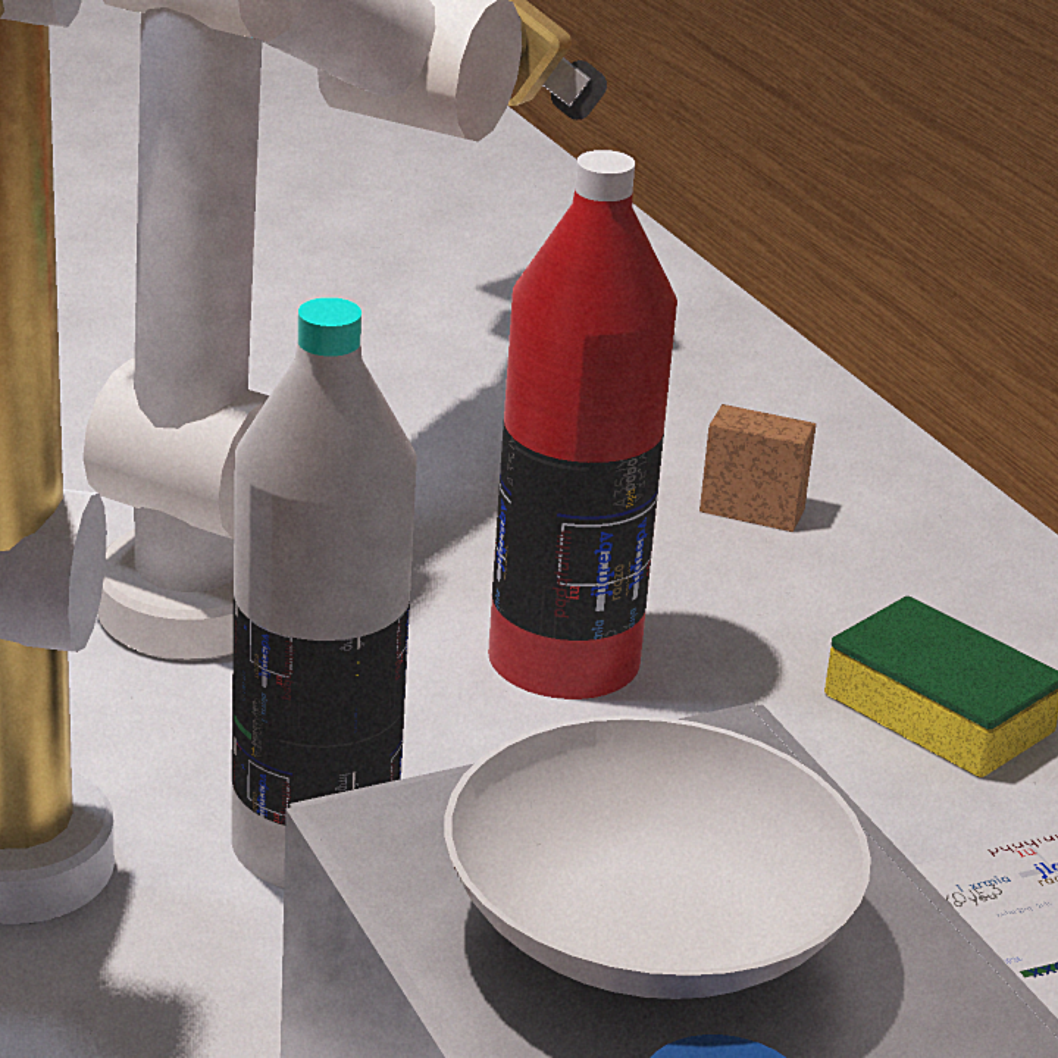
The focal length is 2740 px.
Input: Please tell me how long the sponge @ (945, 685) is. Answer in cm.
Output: Approx. 12 cm
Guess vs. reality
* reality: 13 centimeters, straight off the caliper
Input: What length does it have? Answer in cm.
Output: 13 cm
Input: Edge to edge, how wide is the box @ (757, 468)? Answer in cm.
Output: Approx. 7 cm
